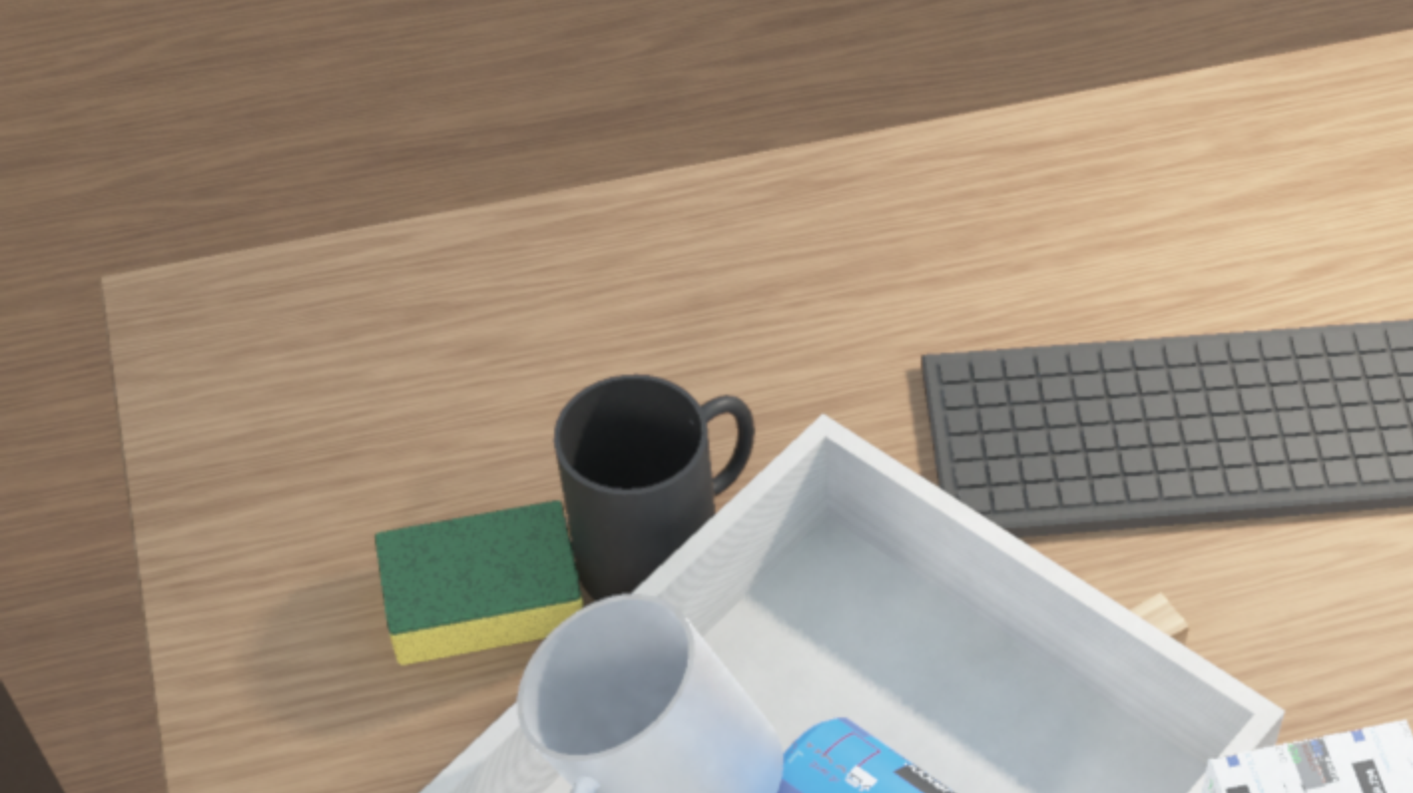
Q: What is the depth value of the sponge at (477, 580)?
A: Estimated at 126.9 cm.
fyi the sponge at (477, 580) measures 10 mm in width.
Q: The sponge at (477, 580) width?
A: Roughly 10 cm. The 10 mm figure must have the wrong number or unit.
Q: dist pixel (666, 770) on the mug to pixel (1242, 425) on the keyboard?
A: ~44.4 cm
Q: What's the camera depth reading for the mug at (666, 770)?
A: 109.1 cm from the camera.
